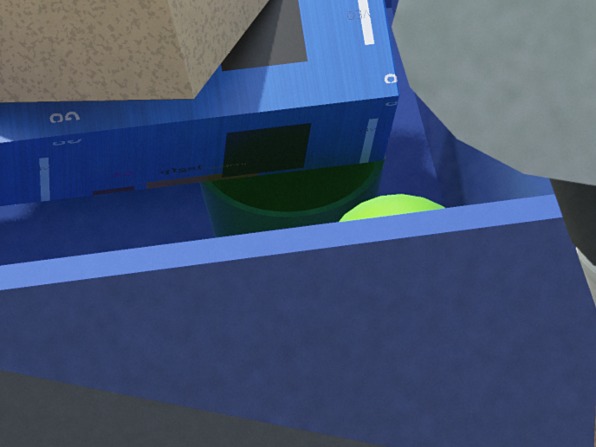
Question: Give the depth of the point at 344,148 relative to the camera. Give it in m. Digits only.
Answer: 1.41

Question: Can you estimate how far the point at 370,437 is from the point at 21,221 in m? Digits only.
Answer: 0.31

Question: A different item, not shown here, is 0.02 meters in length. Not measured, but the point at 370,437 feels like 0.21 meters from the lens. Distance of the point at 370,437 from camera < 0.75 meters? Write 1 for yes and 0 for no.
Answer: 0

